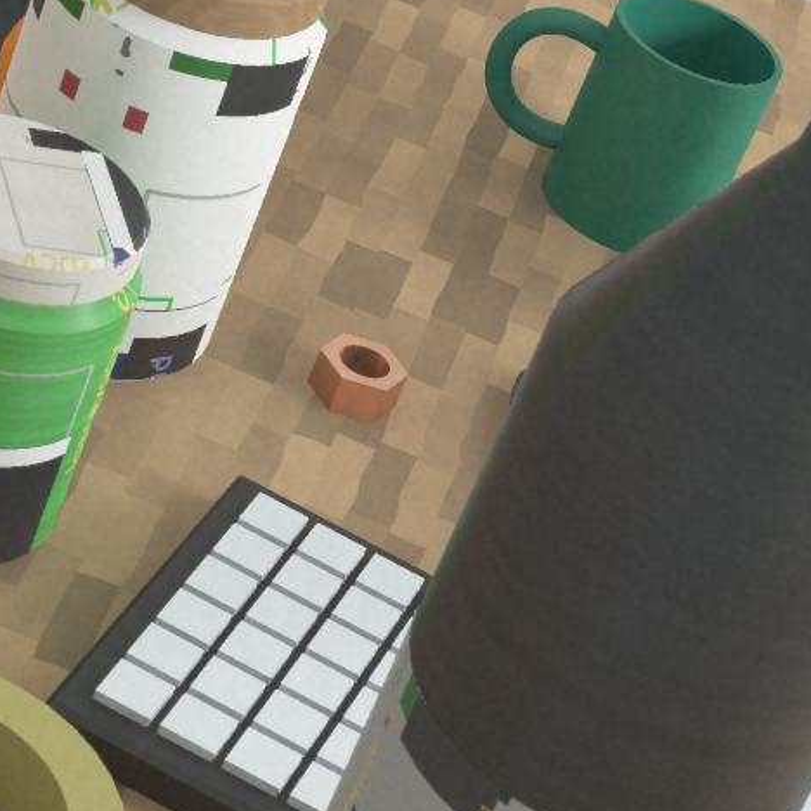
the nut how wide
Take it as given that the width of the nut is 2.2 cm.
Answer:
2.2 cm.
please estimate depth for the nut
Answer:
71.9 cm.
